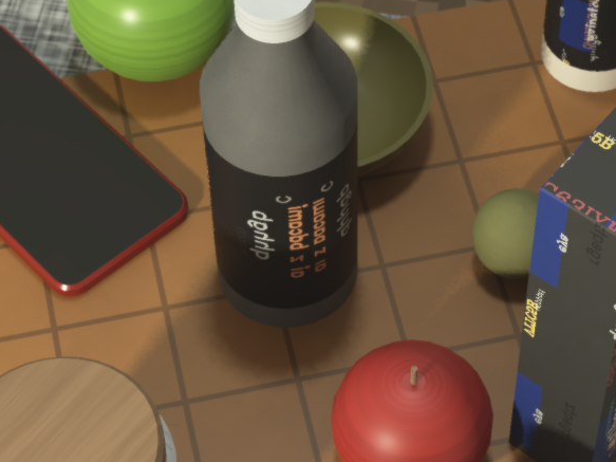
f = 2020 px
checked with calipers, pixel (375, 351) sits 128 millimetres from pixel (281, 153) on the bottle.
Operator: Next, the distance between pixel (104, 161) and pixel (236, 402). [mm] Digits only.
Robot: 191
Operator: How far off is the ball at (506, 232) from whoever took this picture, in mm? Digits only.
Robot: 1193
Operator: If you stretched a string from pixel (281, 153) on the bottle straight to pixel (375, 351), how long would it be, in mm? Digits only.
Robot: 128
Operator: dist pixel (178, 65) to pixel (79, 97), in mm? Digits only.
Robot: 74
